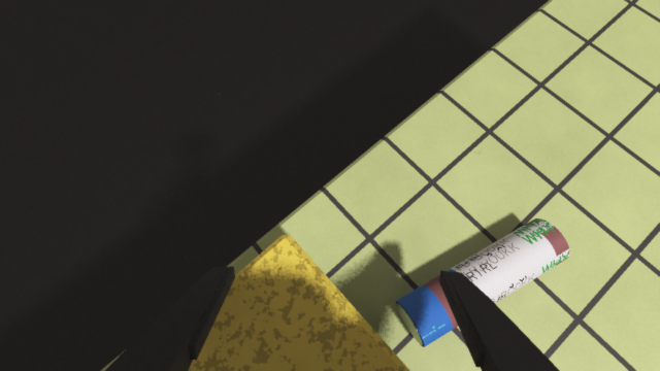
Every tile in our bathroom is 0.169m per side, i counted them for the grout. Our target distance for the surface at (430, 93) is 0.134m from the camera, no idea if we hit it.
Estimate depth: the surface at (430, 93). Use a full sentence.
The surface at (430, 93) sits 1.075m from the camera.
